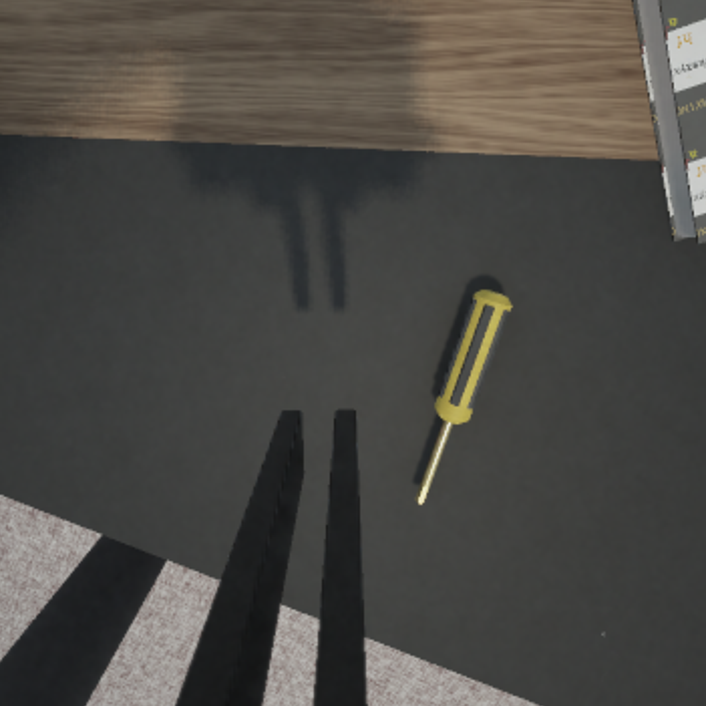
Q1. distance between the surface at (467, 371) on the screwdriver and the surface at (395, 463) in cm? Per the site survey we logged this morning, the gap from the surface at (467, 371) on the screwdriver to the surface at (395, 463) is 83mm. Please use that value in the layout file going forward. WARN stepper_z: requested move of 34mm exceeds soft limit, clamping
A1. 8.3

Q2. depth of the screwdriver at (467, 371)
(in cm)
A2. 23.6

